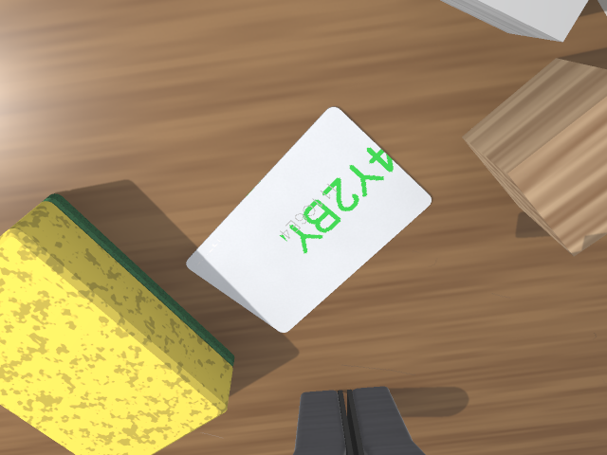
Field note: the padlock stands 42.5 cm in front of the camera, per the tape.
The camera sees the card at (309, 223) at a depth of 17.6 cm.
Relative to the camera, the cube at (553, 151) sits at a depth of 12.7 cm.
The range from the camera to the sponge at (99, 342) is 16.1 cm.
